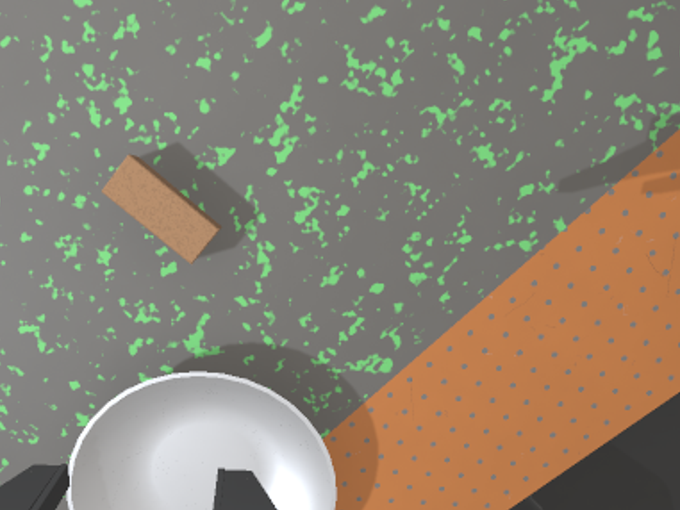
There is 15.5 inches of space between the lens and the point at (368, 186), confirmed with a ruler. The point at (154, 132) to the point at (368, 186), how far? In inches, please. 6.4 inches.
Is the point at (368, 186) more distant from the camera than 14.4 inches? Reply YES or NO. YES.
